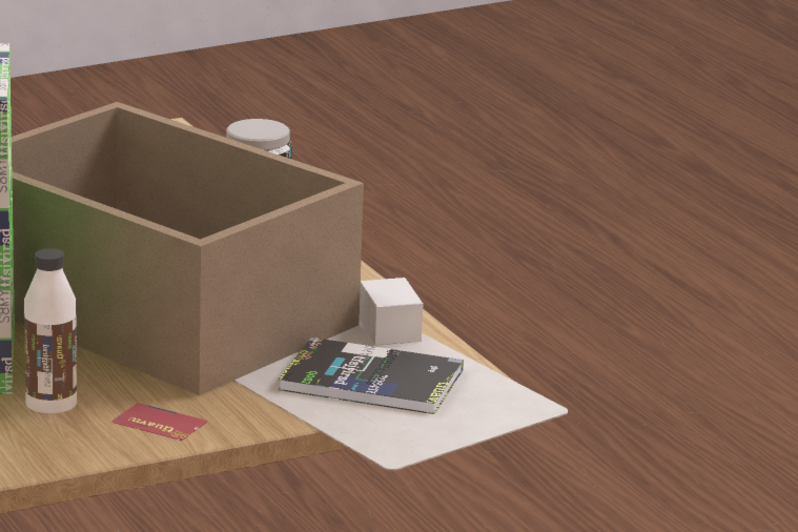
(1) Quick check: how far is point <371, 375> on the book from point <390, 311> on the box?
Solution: 0.4 ft.
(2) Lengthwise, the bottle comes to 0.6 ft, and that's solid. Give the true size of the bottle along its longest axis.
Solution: 0.6 ft.
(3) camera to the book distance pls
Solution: 10.6 ft.
